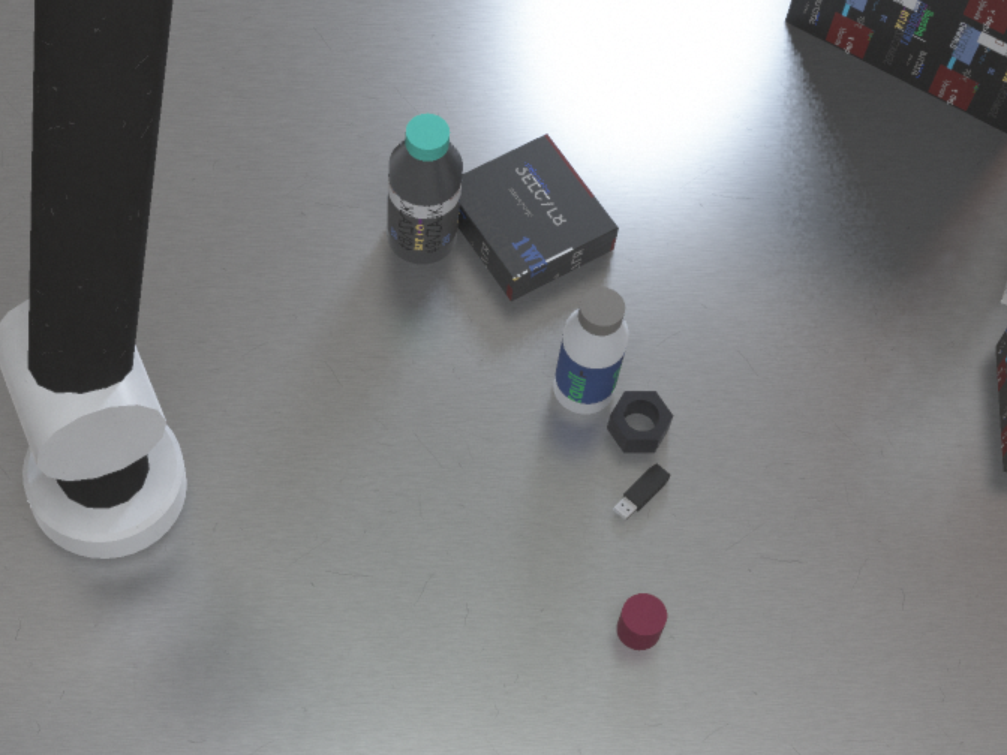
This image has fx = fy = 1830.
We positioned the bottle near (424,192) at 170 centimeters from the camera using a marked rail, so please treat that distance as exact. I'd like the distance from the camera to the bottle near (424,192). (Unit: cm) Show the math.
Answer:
Distance = 170.0 cm (as stated)
Answer: 170.0 cm
